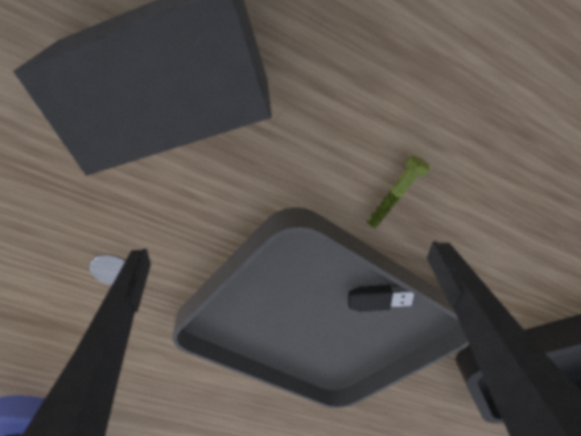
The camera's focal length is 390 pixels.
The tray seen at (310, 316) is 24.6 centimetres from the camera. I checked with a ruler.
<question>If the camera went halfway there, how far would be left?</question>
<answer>12.3 centimetres.</answer>
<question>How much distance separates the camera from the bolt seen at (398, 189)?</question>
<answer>18.5 centimetres.</answer>
